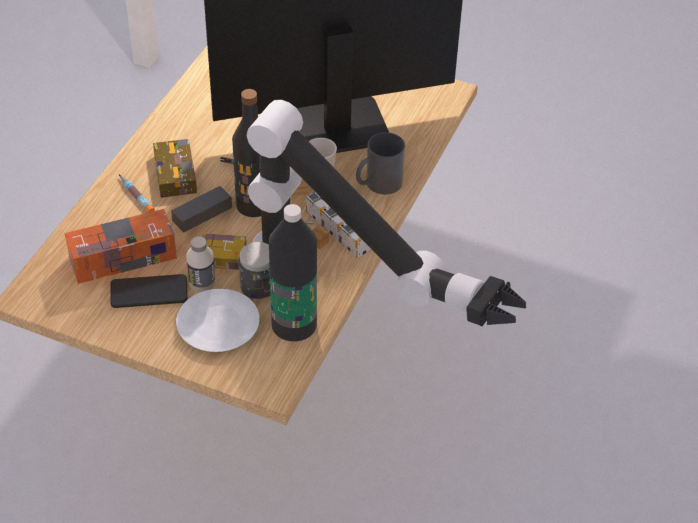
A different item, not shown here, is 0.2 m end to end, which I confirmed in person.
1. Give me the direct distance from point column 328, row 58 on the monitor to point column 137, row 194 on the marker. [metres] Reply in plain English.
Roughly 0.49 m.
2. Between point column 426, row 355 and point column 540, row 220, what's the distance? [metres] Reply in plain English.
0.59 m
